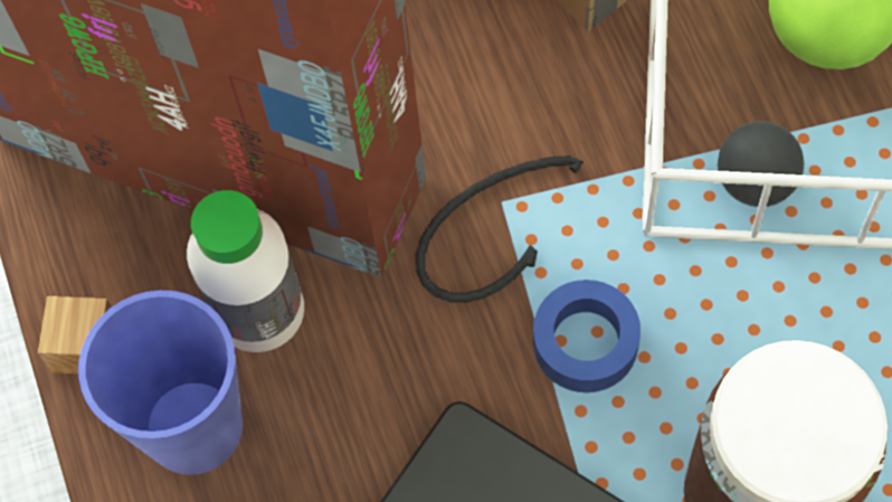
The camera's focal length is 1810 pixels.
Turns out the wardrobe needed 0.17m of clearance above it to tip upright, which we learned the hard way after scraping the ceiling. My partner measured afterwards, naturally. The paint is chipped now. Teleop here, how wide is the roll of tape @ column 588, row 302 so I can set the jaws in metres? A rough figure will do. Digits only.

0.05

